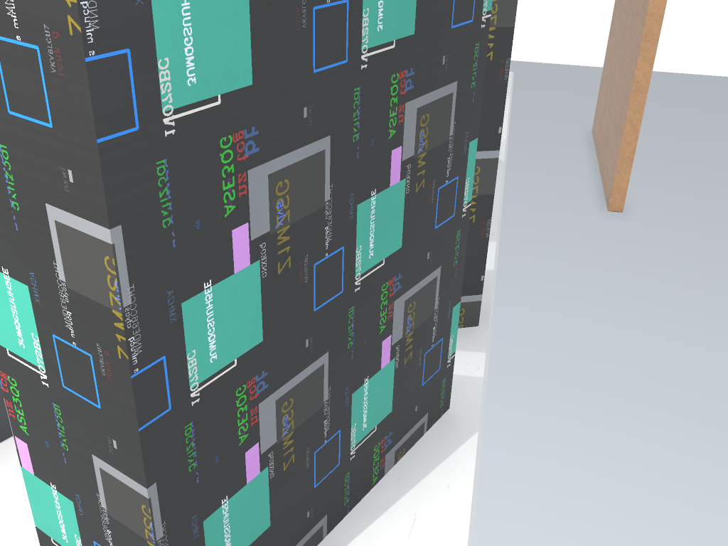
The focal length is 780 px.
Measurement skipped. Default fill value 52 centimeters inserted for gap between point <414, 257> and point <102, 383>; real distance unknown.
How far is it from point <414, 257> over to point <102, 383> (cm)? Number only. 13.2
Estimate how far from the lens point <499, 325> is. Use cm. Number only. 208.6
